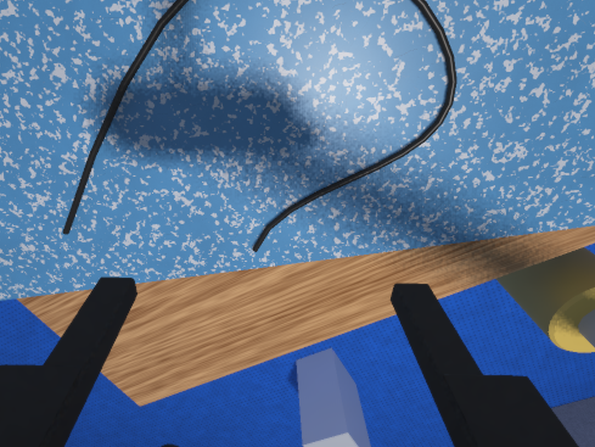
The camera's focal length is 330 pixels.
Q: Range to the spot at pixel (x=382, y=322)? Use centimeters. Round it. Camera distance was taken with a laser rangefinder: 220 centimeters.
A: 220 centimeters
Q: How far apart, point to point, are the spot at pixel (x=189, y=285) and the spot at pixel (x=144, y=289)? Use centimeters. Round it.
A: 6 centimeters
